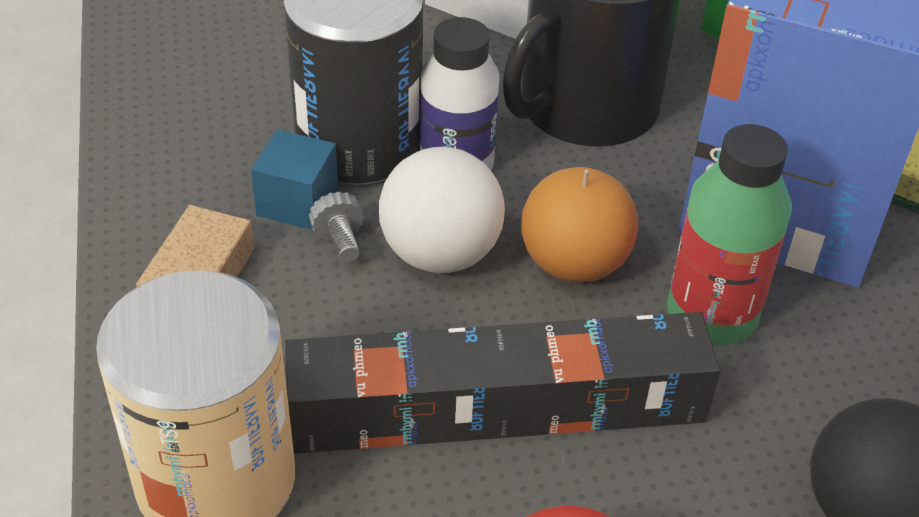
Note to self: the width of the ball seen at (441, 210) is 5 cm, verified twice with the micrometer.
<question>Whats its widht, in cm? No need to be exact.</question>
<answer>5 cm</answer>
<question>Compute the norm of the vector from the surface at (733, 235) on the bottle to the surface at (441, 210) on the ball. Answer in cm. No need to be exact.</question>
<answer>11 cm</answer>
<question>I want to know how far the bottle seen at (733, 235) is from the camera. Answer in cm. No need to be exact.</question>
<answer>48 cm</answer>
